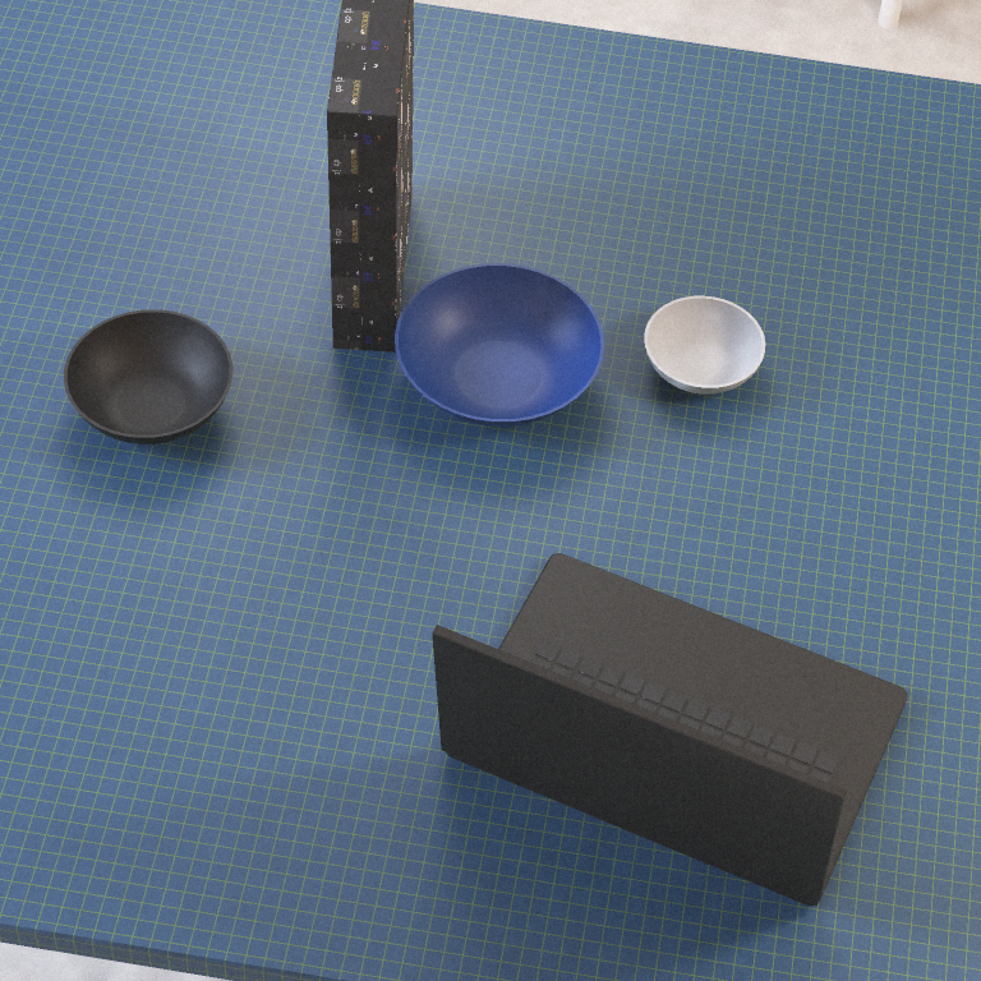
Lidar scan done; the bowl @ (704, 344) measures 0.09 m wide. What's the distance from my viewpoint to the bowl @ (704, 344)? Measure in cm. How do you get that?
Actual size = 9.0 cm (from the question)
Endpoints: (645, 345), (764, 345)
Size in the image = 764 - 645 = 119 px
Focal length ≈ 2540 px
Depth = focal length × actual size / size in the image = 2540 × 9.0 / 119 = 192.1 cm
